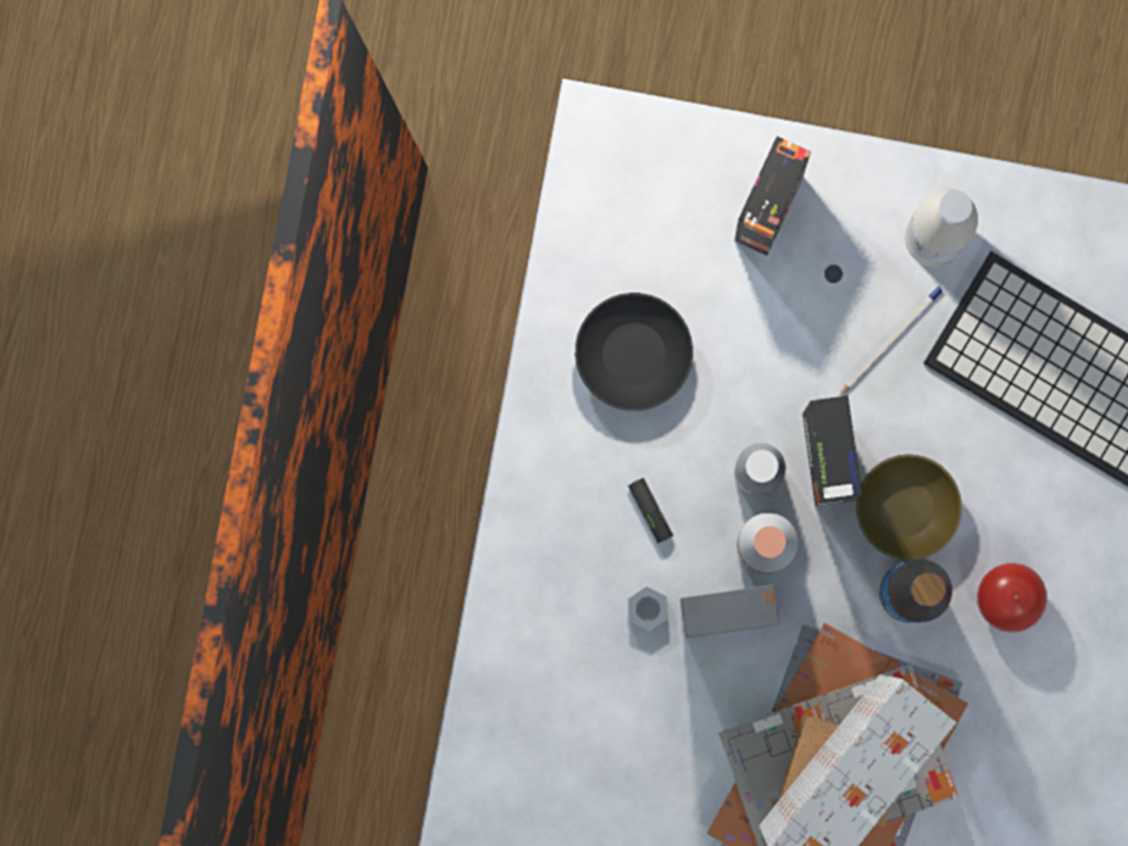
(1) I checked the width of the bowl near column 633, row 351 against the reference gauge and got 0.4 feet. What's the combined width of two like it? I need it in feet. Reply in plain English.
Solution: Going by the figure you gave, it's 0.8 feet.
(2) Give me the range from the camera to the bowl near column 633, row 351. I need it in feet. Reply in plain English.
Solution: 10.8 feet.
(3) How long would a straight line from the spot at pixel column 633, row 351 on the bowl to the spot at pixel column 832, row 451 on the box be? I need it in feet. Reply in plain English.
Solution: It comes to 1 foot.
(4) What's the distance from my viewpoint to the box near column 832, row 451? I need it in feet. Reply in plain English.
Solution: It's 10.2 feet away.
